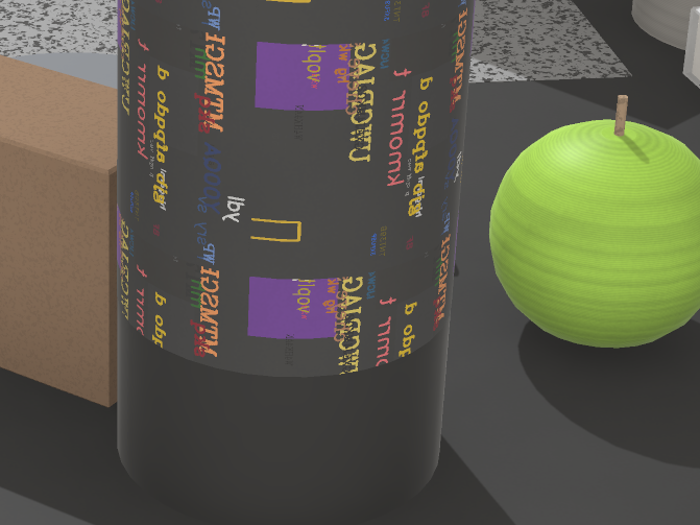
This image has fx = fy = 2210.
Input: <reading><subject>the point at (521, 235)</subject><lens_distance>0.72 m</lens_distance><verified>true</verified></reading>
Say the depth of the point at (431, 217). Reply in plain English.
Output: Depth: 0.619 m.
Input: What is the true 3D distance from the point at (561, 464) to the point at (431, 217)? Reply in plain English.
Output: Straight line: 0.108 m.
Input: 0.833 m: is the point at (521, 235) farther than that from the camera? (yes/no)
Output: no
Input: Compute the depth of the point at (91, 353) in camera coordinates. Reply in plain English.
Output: The camera is 0.693 m from the point at (91, 353).
